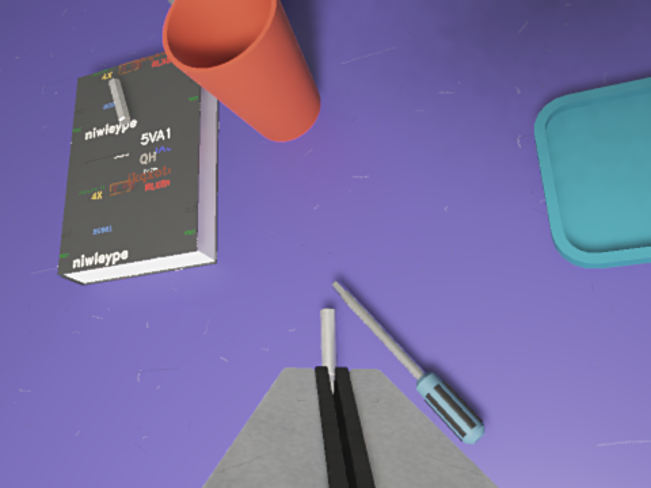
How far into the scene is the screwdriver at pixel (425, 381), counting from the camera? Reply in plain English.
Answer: I'd estimate 361 millimeters.
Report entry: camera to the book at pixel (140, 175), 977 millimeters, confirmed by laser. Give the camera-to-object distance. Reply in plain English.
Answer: It's 977 millimeters, as stated.
